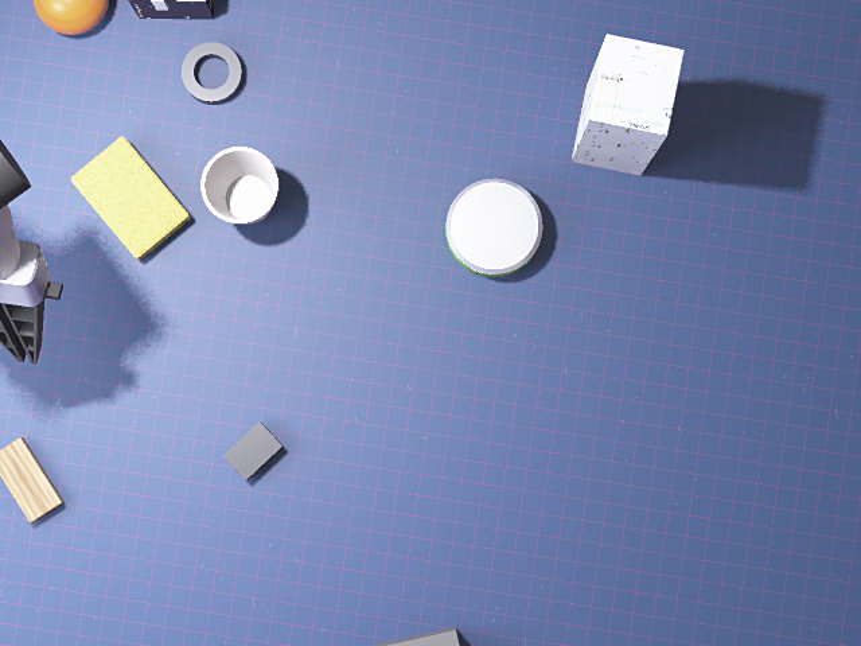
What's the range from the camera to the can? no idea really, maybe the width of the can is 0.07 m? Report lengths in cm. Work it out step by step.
True size ≈ 8.4 cm
Edge pixels: (445, 228), (541, 228)
Size in the image = 541 - 445 = 96 px
Focal length ≈ 2050 px
Distance from the camera = focal length * true size / size in the image = 2050 * 8.4 / 96 = 179.4 cm
